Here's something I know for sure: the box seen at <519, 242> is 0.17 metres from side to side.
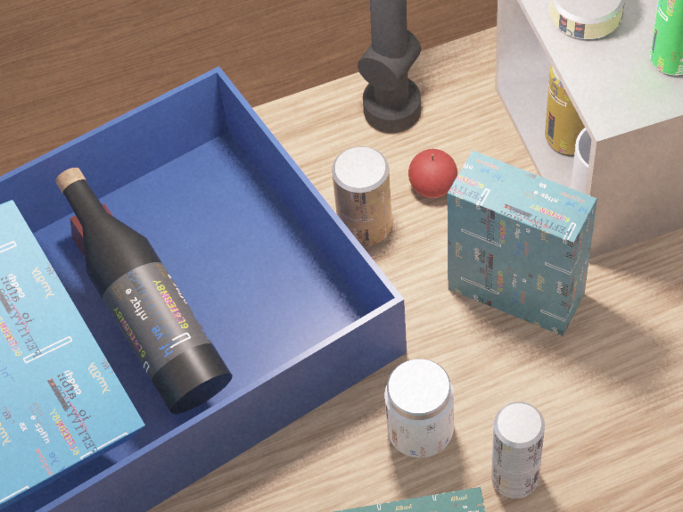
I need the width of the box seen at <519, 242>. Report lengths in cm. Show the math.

True size ≈ 17.0 cm (as stated)
So the width is 17.0 cm.
